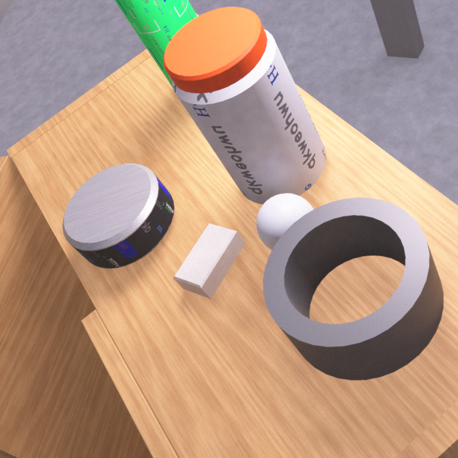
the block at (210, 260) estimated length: 5.2 cm
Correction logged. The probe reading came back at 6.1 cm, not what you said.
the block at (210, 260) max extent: 6.1 cm
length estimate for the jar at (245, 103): 16.8 cm
